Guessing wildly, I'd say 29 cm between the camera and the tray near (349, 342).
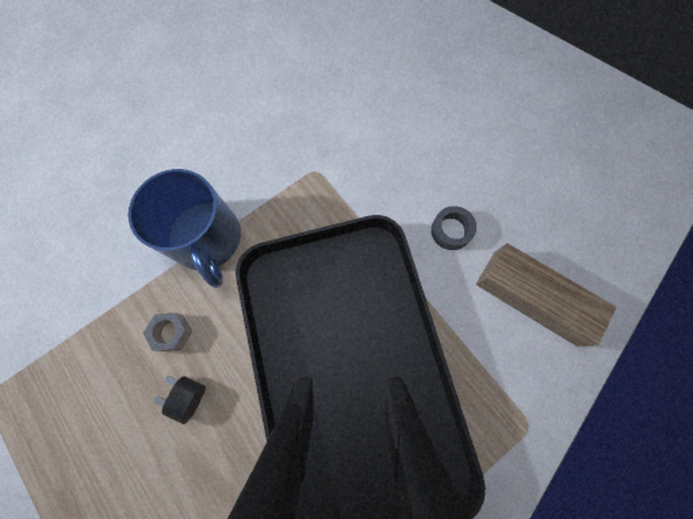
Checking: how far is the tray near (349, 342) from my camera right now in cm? approx. 39.5 cm
